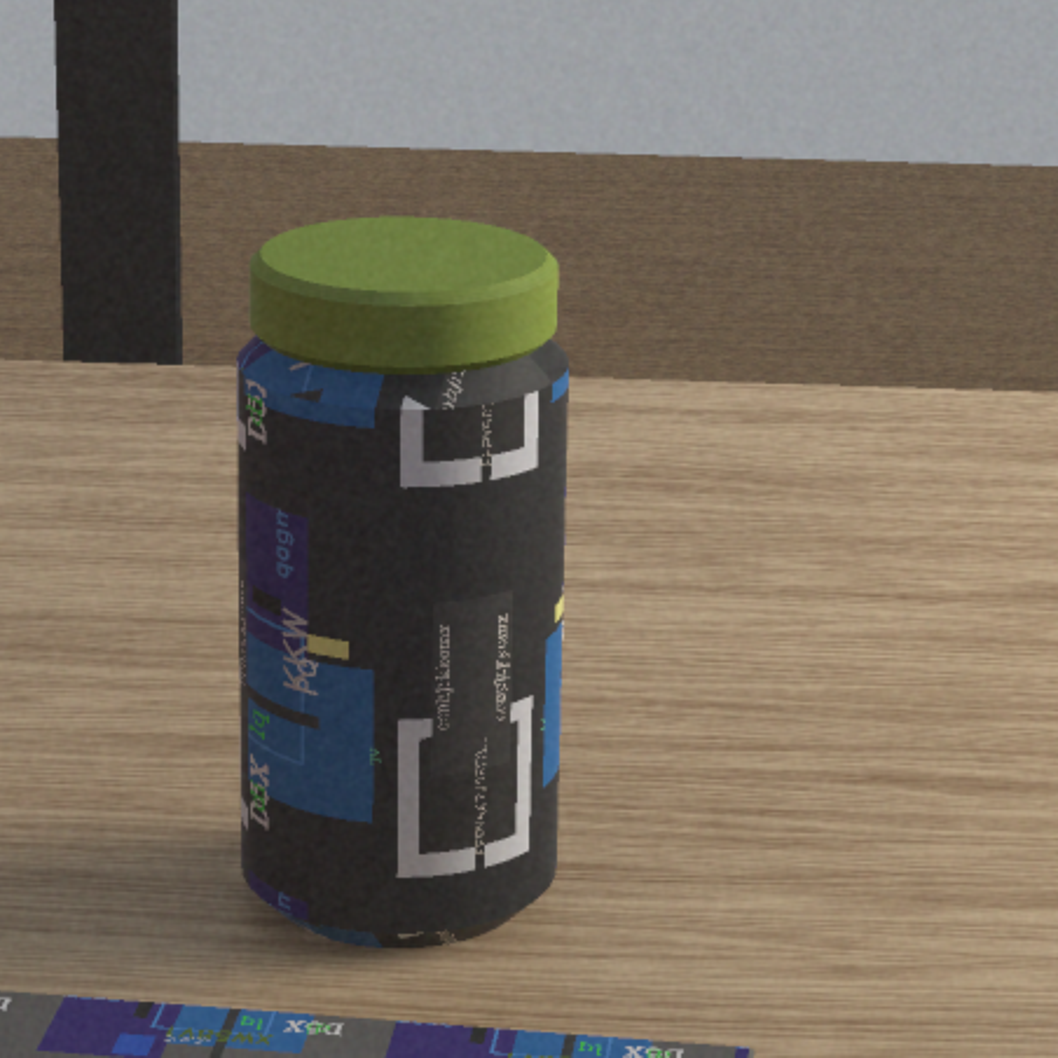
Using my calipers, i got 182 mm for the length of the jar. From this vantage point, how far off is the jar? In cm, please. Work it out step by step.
True span = 18.2 cm (as stated)
Opposite edges: (402, 218), (402, 946)
Span in the image = 946 - 218 = 728 px
Focal length ≈ 3380 px
Depth = focal length · true span / span in the image = 3380 · 18.2 / 728 = 84.5 cm
